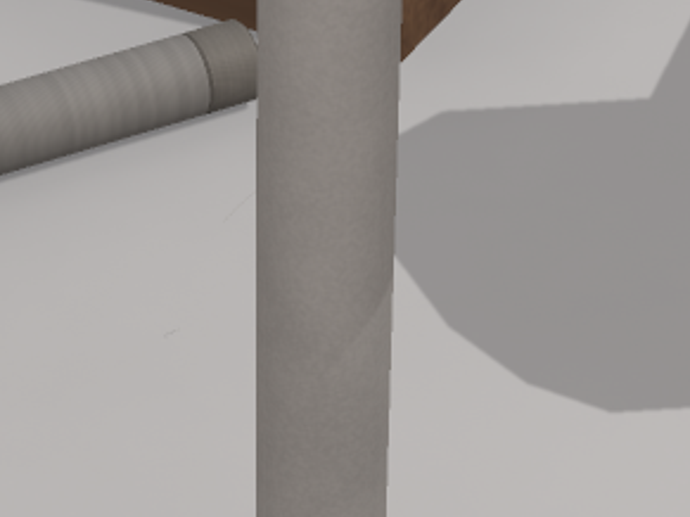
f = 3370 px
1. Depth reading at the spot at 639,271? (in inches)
24.5 inches
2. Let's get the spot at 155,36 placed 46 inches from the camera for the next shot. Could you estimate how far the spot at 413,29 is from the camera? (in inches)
26.7 inches
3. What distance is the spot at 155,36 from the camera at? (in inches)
27 inches
